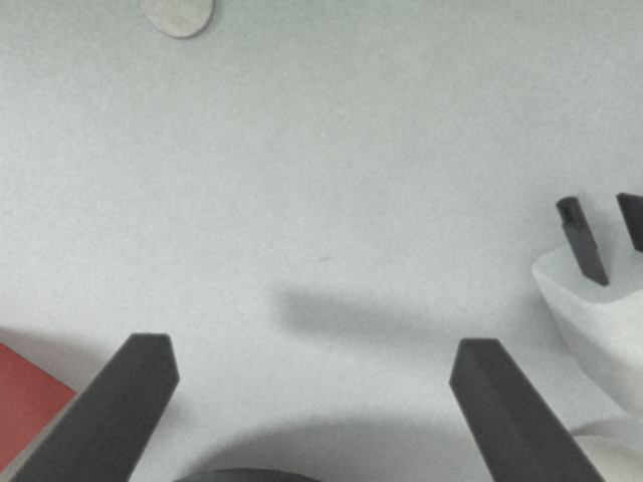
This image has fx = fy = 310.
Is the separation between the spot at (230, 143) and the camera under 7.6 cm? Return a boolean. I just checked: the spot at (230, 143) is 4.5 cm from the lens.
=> True
